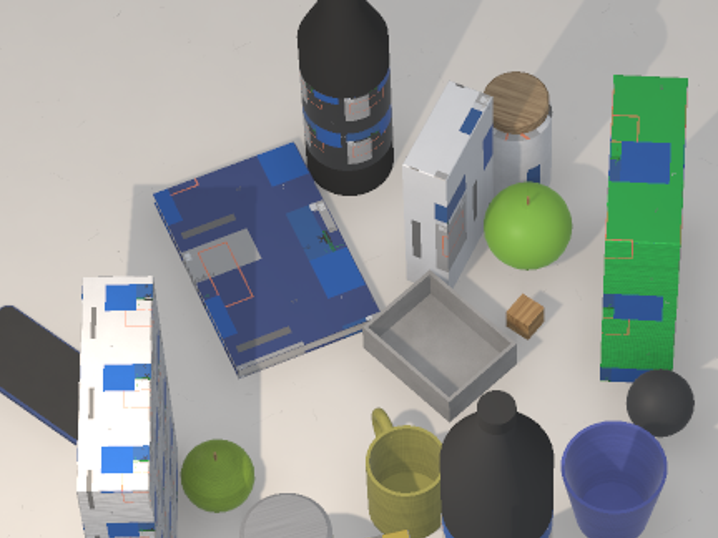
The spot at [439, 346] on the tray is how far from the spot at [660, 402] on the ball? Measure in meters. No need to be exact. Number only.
0.2
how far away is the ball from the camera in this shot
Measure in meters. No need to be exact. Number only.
3.4
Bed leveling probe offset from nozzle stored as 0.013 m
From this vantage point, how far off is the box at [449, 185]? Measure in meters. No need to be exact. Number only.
3.4
